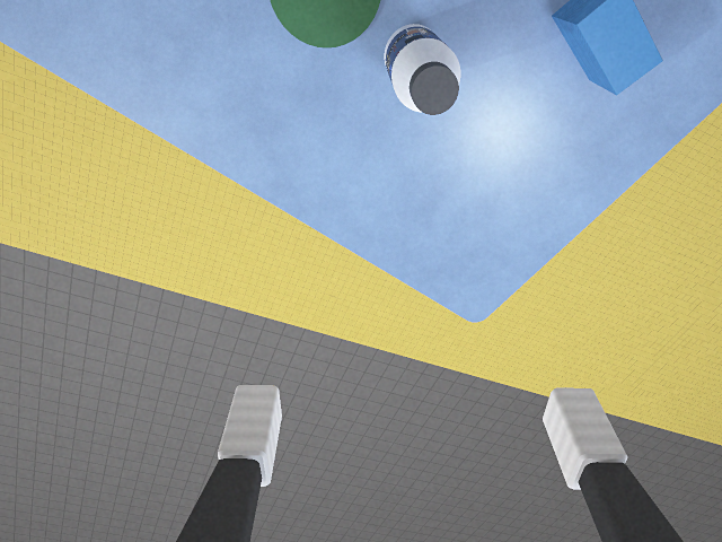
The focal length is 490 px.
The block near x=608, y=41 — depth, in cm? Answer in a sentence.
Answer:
The camera is separated from the block near x=608, y=41 by 35.6 cm.
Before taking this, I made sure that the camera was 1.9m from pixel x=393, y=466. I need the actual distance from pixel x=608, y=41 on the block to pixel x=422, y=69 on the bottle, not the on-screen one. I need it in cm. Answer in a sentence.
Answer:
The Euclidean distance from pixel x=608, y=41 on the block to pixel x=422, y=69 on the bottle measures 16.1 cm.
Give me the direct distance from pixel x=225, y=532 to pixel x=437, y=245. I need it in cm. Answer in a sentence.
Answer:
The vector from pixel x=225, y=532 to pixel x=437, y=245 has a length of 46.7 cm.
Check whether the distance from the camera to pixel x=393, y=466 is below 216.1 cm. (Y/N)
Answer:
Y
